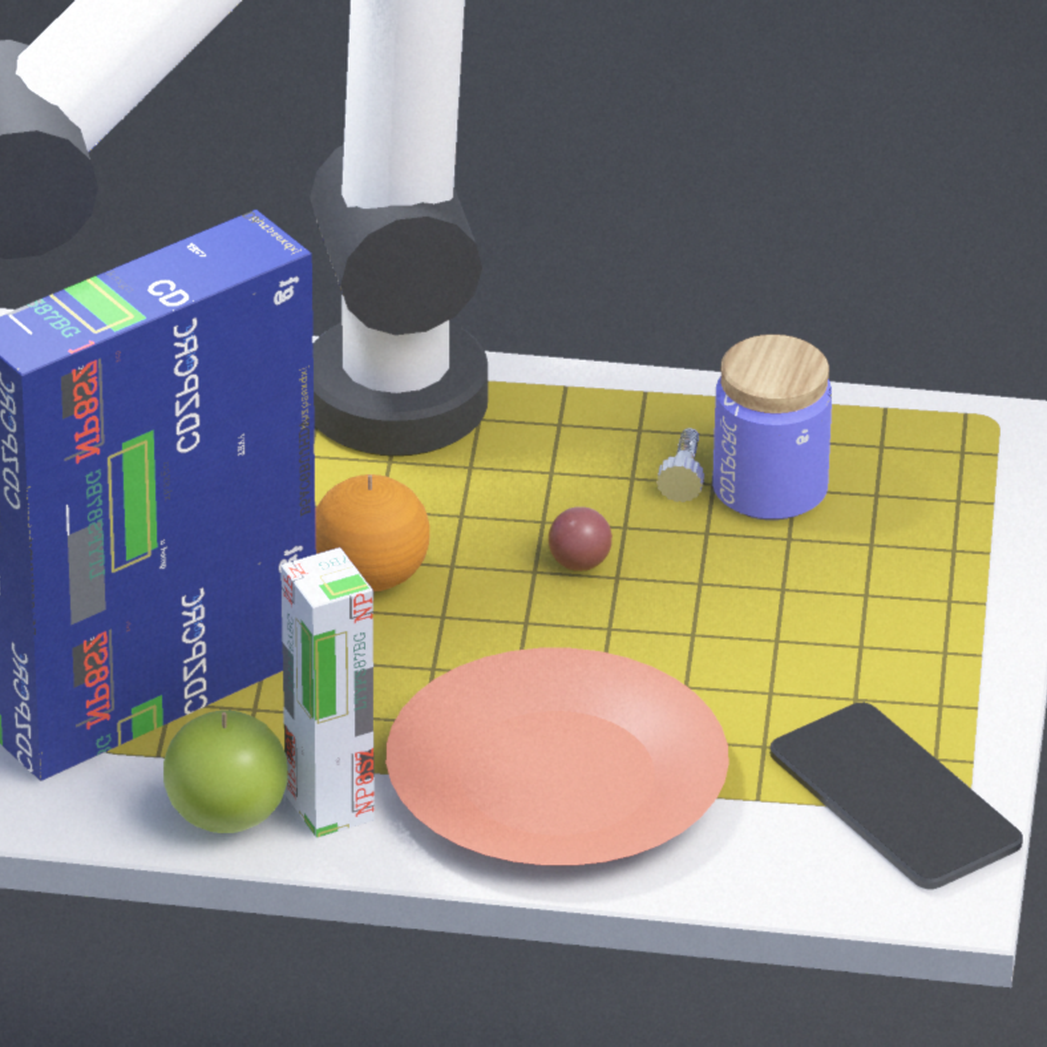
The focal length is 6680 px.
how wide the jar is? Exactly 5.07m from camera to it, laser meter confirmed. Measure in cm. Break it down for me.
Depth = 507.0 cm (as stated)
Opposite edges: (715, 425), (830, 429)
Span in pixels = √((830 - 715)² + (429 - 425)²) = 115 px
True span = depth · span in pixels / focal length = 507.0 · 115 / 6680 = 8.7 cm
